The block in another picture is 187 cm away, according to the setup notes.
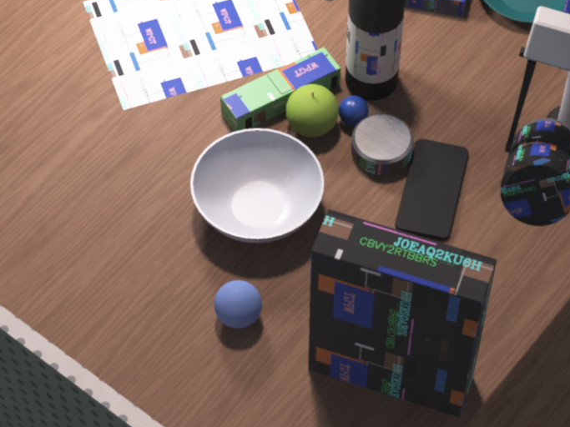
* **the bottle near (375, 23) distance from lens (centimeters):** 227
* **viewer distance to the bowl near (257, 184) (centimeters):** 233
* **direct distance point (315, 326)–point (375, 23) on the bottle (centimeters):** 45
